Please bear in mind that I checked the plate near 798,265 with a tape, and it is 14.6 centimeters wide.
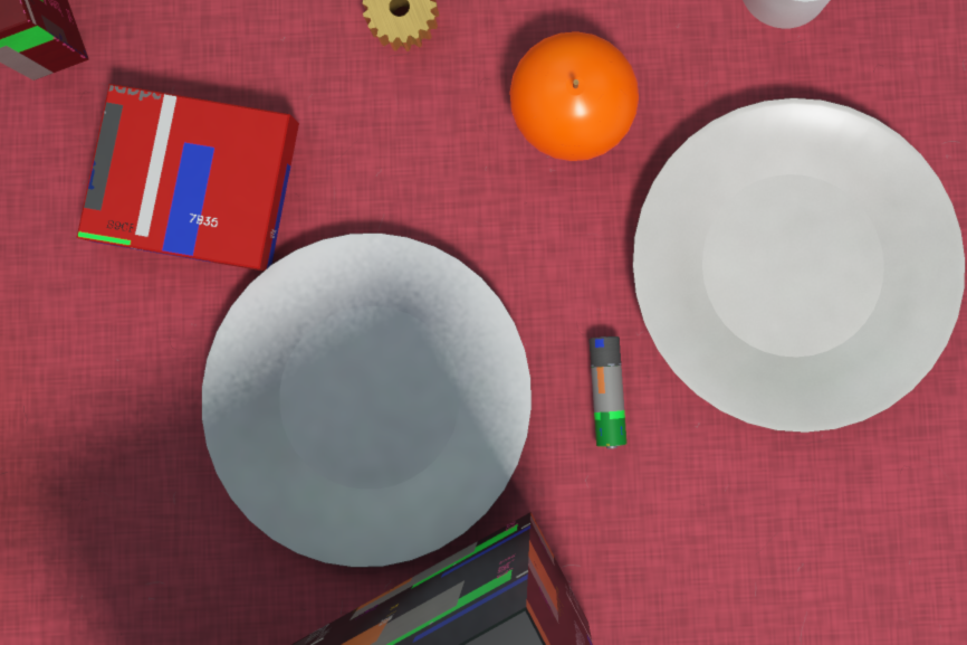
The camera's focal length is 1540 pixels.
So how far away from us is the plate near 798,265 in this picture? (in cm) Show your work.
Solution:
Actual size = 14.6 cm, as given
Endpoints: (652, 338), (944, 192)
Apparent size = √((944 − 652)² + (338 − 192)²) = 326 px
Distance from the camera = focal length × actual size ÷ apparent size = 1540 × 14.6 ÷ 326 = 69.0 cm
